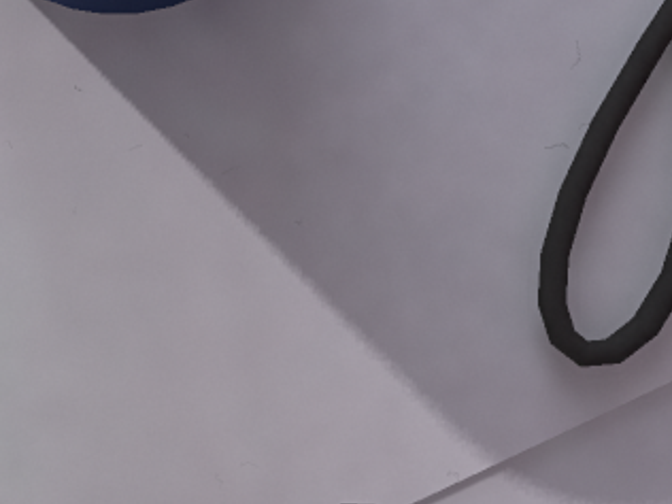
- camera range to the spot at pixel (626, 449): 0.17 meters
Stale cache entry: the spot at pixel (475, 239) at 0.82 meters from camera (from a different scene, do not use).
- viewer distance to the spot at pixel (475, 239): 0.17 meters
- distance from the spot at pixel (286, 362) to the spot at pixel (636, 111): 0.08 meters
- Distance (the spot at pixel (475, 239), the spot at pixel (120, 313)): 0.07 meters
